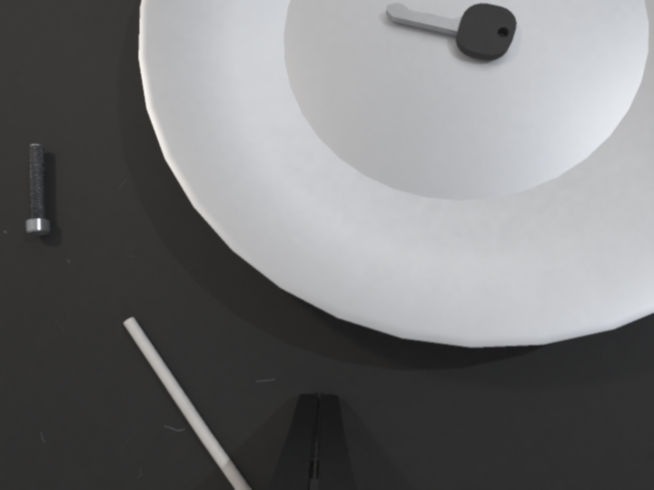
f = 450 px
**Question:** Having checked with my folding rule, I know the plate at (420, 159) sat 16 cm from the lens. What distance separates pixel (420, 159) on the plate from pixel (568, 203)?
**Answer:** I get 5.1 cm.

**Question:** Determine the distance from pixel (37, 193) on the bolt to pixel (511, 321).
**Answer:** I get 17.5 cm.

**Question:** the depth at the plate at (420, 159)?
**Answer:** 16 cm from the camera.

